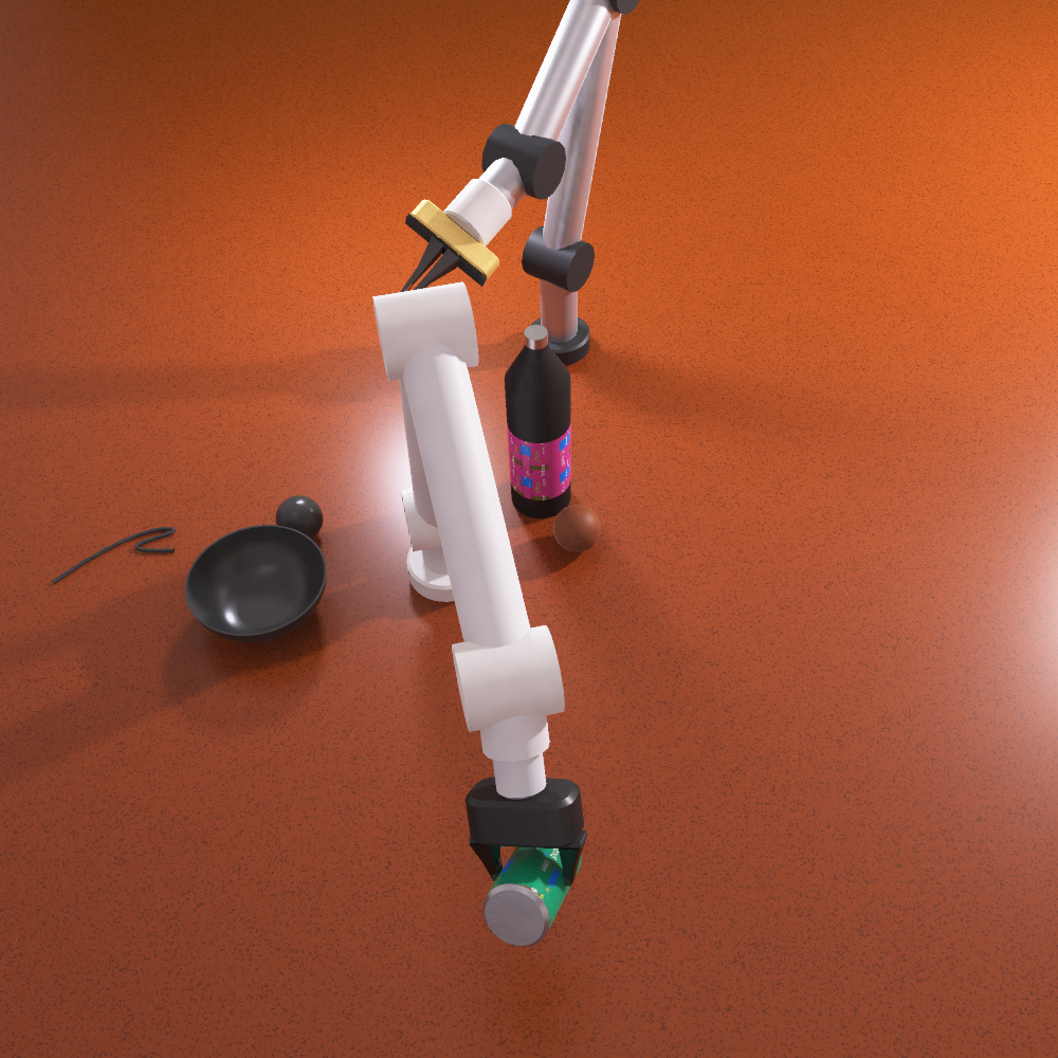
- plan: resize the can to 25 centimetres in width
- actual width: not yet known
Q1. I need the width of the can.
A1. The can: about 6 centimetres.

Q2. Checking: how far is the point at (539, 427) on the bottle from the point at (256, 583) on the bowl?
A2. Roughly 45 centimetres in a straight line.

